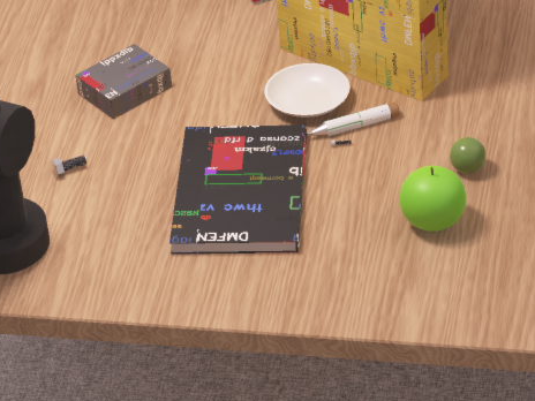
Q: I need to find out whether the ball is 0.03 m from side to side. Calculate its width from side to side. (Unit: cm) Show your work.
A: Depth ≈ 250.7 cm
Endpoints: (450, 155), (485, 155)
Span in pixels = 485 − 450 = 35 px
Focal length ≈ 2320 px
Actual span = depth × span in pixels / focal length = 250.7 × 35 / 2320 = 3.8 cm
